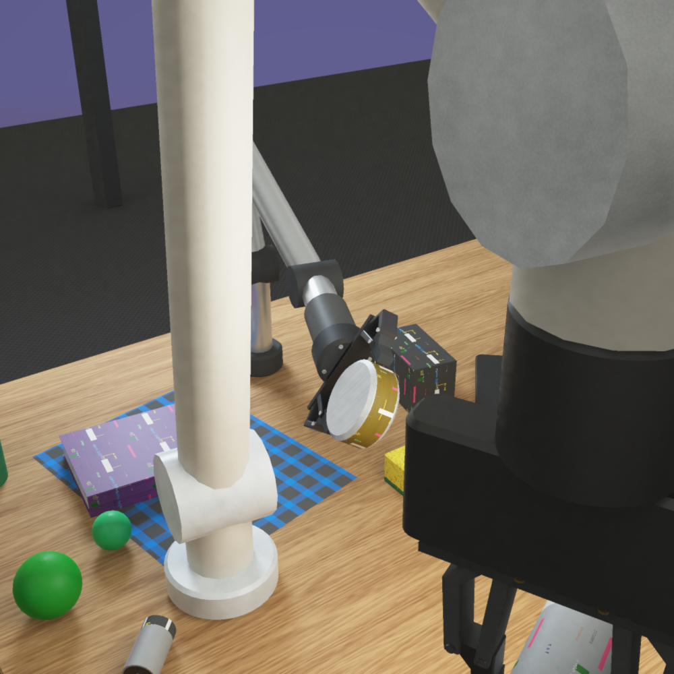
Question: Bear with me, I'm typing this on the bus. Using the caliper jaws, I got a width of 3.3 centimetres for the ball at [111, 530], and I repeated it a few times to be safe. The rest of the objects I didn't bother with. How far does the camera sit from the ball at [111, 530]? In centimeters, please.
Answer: 75.1 centimetres

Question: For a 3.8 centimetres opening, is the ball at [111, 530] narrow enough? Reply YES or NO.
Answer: YES

